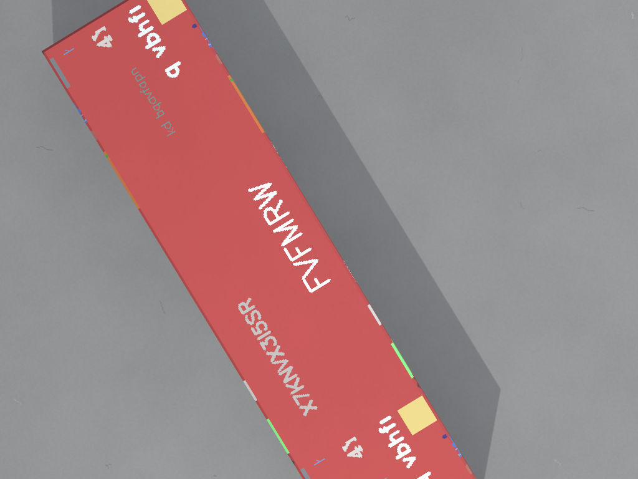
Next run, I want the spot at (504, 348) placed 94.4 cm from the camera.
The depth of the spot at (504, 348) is 81.3 cm.
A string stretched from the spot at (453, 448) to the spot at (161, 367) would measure 10.4 cm.
